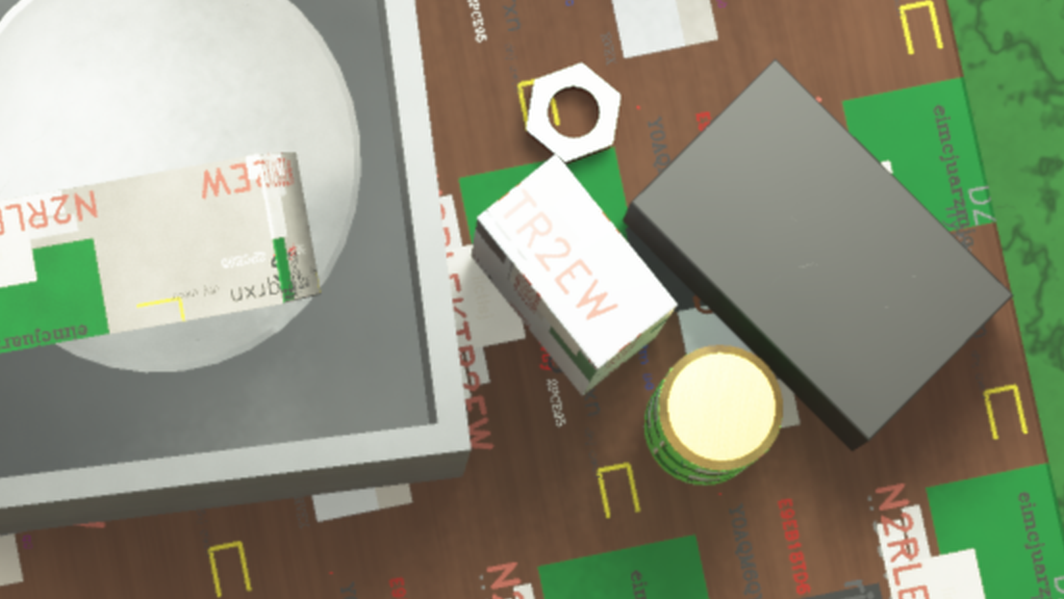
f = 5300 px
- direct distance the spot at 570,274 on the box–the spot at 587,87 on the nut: 18 cm
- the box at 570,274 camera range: 221 cm
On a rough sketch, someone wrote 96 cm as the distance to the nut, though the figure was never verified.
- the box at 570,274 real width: 8 cm
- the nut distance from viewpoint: 238 cm
